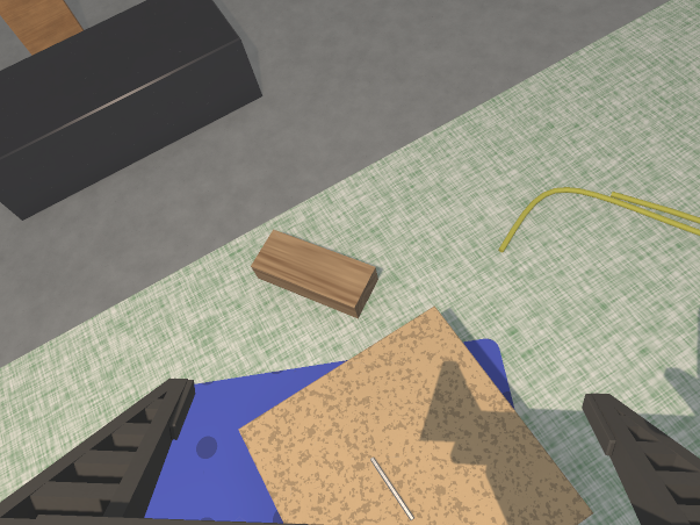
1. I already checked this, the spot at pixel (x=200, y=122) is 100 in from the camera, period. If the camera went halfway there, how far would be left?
50 in.
